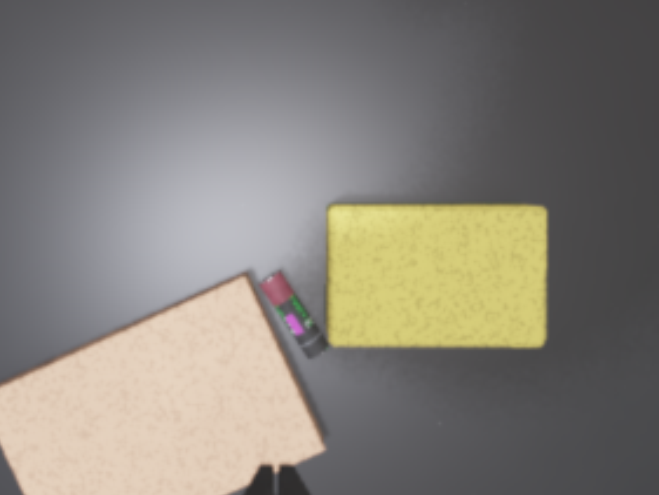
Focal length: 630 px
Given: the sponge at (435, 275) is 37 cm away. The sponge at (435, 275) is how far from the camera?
37 cm
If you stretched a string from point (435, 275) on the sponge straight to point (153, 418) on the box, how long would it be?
about 19 cm
